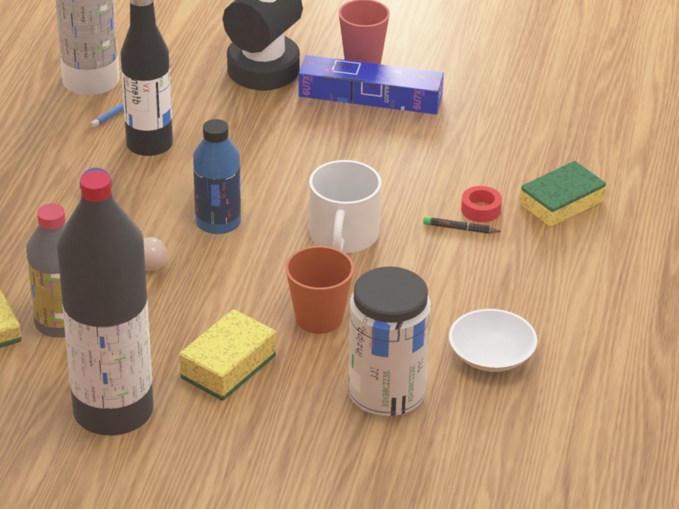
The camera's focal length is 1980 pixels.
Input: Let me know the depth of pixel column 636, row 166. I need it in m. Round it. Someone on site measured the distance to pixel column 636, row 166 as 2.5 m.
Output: 2.5
